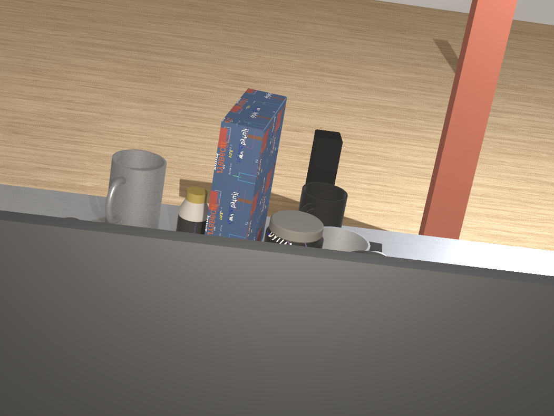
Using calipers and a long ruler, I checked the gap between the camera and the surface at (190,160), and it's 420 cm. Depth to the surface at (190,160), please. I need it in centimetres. 420
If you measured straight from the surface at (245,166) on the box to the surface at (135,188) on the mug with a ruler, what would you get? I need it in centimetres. 22
